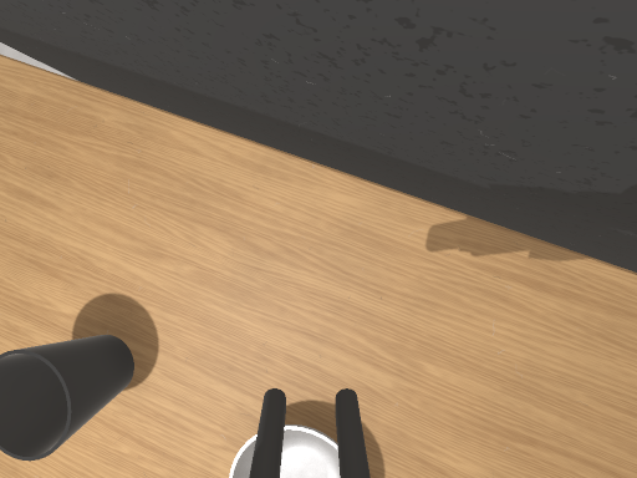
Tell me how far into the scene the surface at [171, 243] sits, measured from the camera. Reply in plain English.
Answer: The z-distance from the camera to the surface at [171, 243] is 341 mm.
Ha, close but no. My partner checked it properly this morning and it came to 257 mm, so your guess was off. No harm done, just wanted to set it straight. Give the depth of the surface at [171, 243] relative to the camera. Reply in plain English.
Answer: The distance between the lens and the surface at [171, 243] is 257 mm.
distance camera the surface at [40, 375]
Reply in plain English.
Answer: Measured from the camera, the surface at [40, 375] is 241 mm away.
